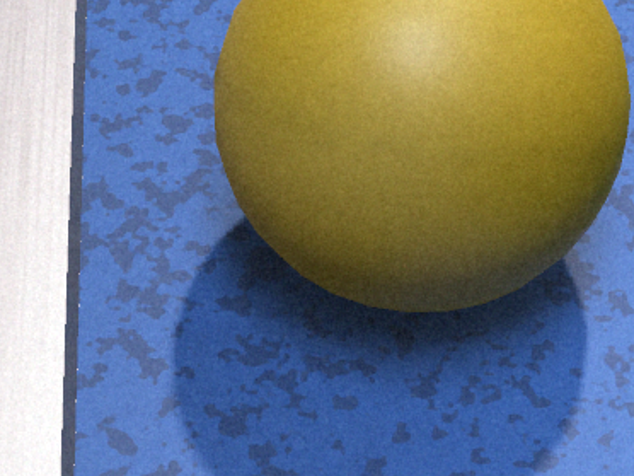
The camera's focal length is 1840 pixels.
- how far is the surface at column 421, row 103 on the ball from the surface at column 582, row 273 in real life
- approximately 5.7 centimeters
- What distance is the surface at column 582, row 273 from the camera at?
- approximately 27 centimeters
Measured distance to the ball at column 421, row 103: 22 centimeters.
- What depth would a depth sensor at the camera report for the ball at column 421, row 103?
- 22 centimeters
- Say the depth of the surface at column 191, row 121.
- approximately 28.4 centimeters
